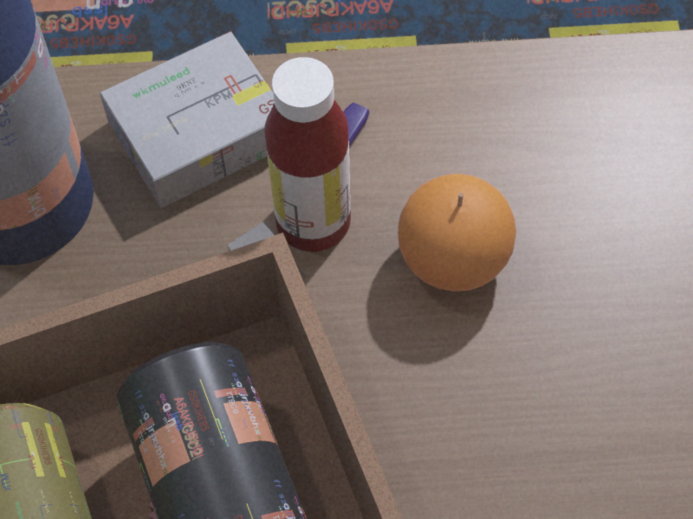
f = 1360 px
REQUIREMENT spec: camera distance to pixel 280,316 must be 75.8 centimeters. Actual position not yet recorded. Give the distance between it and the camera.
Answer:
About 75 centimeters
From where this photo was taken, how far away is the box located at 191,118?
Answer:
About 78 centimeters
